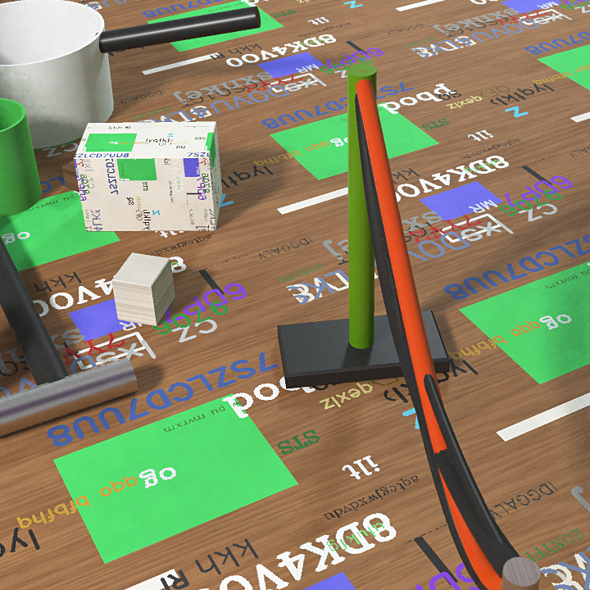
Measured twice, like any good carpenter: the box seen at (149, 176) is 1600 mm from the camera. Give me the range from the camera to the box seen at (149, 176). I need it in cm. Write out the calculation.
Distance = 160.0 cm (given)
No estimate is needed, so the answer is 160.0 cm.
